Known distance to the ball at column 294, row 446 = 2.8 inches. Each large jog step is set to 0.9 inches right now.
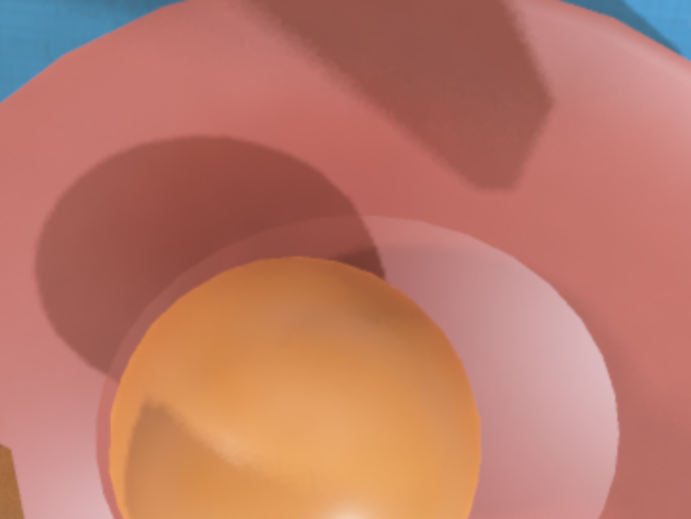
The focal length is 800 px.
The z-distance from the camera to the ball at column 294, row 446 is 2.8 inches.
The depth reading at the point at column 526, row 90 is 3.6 inches.
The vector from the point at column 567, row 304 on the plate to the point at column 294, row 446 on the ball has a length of 2.1 inches.
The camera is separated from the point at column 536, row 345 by 4.5 inches.
